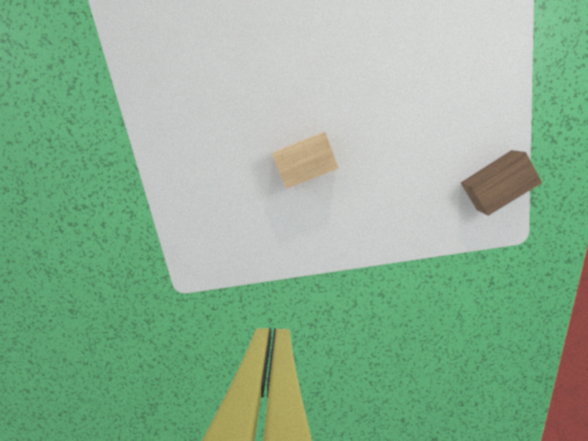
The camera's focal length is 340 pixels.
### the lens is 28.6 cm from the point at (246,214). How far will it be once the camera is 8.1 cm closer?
That comes to 20.5 cm.

